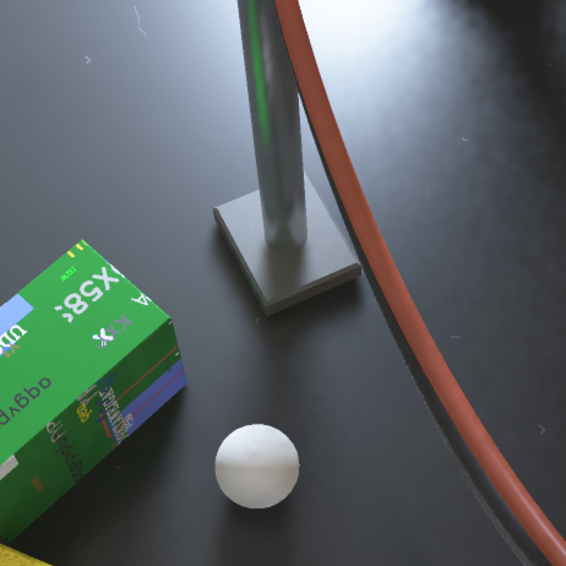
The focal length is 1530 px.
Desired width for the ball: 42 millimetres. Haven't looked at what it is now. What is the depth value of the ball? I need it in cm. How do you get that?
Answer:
True span ≈ 4.1 cm
Endpoints: (227, 496), (285, 438)
Span in pixels = √((285 - 227)² + (496 - 438)²) = 82 px
Depth = focal length · true span / span in pixels = 1530 · 4.1 / 82 = 76.5 cm
